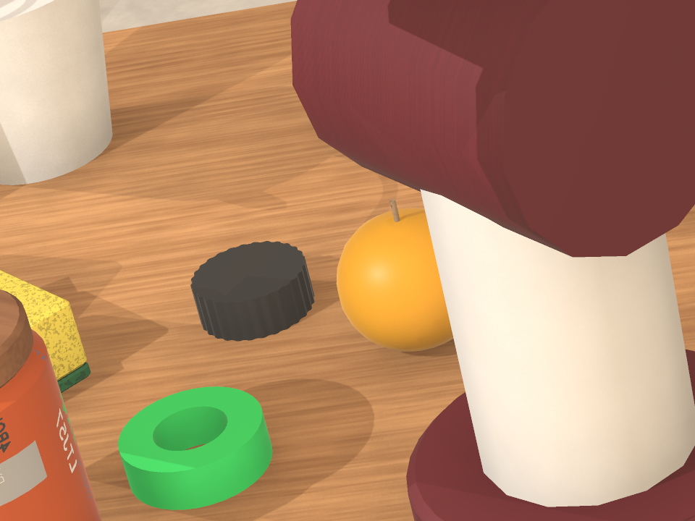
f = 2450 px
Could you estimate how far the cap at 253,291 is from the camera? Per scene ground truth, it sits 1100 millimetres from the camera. 1100 millimetres
